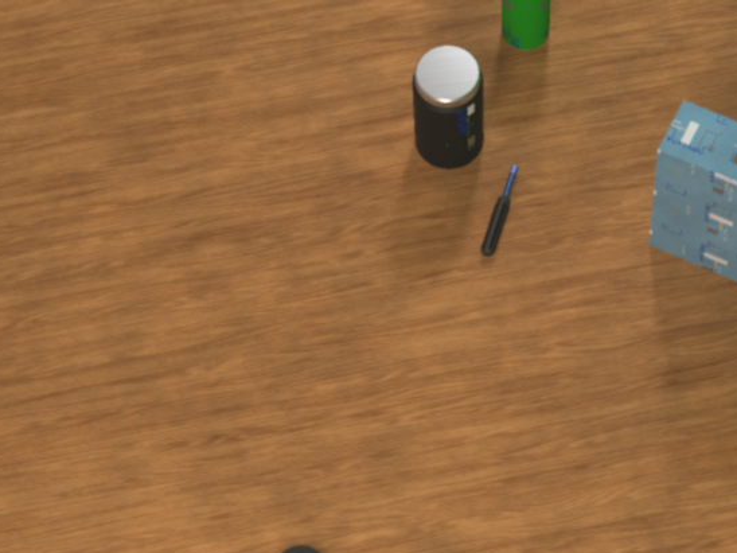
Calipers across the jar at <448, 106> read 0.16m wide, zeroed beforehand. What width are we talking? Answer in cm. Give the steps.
Physical size ≈ 16.0 cm (from the question)
Answer: 16.0 cm
